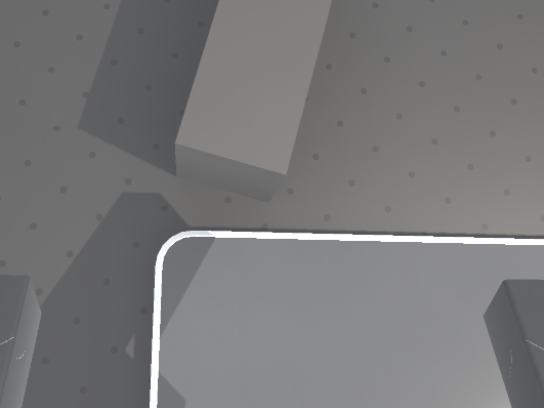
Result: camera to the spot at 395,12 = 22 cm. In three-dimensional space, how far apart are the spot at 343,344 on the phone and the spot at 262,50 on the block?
8.3 cm
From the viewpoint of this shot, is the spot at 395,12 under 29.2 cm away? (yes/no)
yes
